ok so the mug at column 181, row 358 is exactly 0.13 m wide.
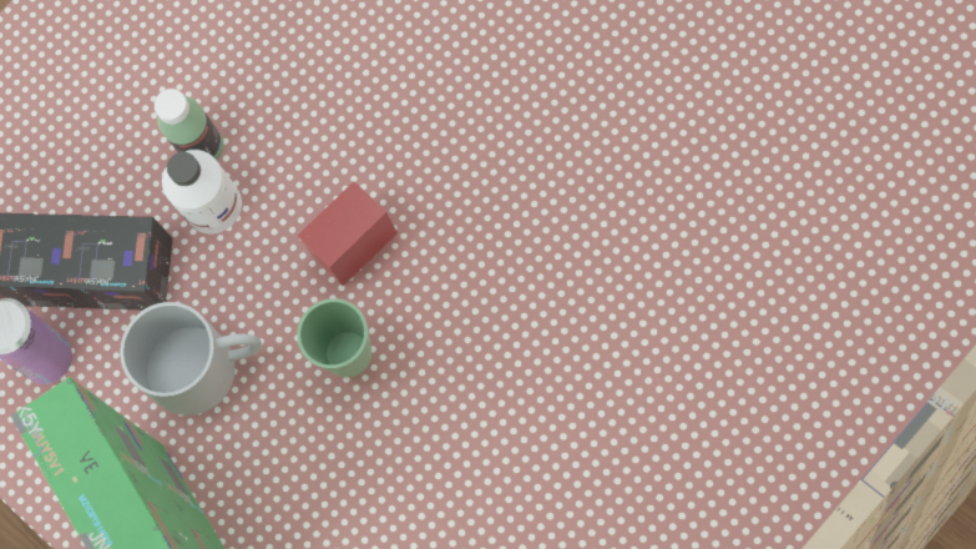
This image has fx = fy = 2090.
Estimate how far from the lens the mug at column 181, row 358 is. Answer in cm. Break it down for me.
Actual size = 13.0 cm (given)
Endpoints: (136, 316), (230, 387)
Apparent size = sqrt((230 - 136)^2 + (387 - 316)^2) = 118 px
Distance from the camera = focal length * actual size / apparent size = 2090 * 13.0 / 118 = 230.3 cm
